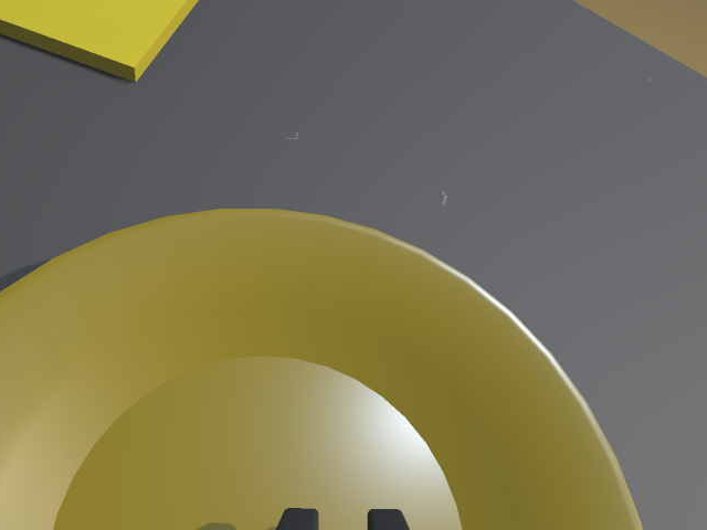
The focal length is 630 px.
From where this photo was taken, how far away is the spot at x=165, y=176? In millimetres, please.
225
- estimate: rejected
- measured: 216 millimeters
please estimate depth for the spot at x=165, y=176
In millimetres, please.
216
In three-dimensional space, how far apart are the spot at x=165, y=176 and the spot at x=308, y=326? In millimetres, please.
77
